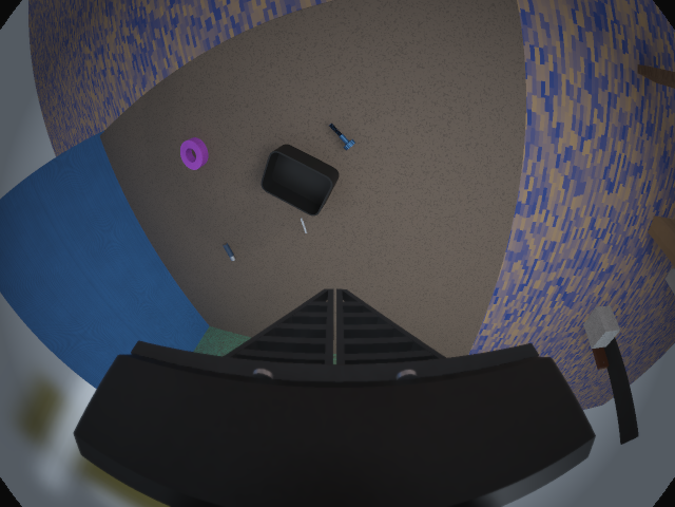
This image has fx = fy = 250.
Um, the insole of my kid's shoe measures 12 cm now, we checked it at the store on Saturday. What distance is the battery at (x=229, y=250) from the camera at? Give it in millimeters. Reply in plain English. The battery at (x=229, y=250) is at a depth of 591 mm.
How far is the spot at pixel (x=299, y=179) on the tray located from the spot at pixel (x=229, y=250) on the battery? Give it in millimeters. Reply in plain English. The direct distance between the spot at pixel (x=299, y=179) on the tray and the spot at pixel (x=229, y=250) on the battery works out to 291 mm.
